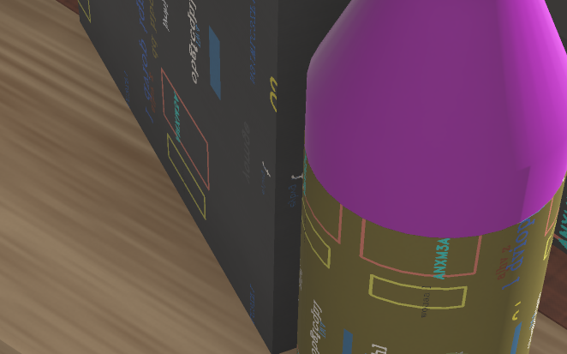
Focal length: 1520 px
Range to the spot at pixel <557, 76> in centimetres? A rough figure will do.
About 30 cm
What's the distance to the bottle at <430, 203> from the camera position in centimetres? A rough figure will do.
About 30 cm
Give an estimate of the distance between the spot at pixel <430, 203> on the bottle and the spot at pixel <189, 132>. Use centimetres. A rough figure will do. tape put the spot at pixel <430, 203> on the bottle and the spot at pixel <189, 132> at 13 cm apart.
13 cm
